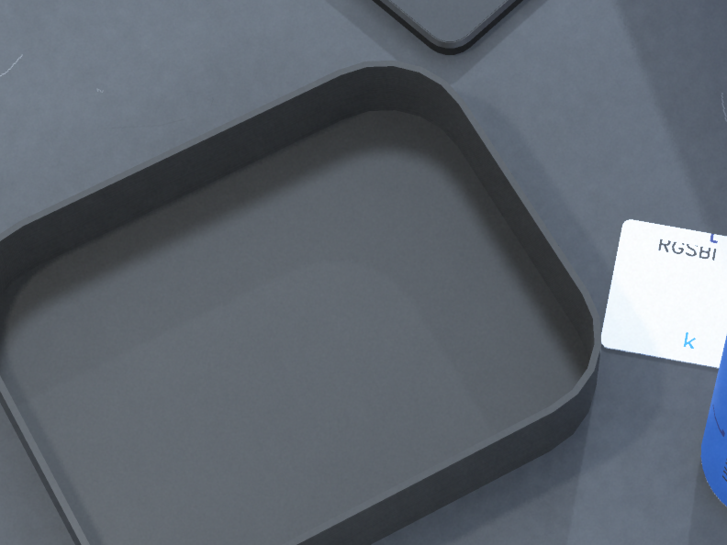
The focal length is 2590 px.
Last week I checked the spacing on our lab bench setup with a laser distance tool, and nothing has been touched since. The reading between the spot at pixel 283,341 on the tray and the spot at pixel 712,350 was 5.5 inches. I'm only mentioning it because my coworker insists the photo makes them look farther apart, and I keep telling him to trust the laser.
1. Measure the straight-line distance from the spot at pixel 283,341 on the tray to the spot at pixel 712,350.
5.5 inches.
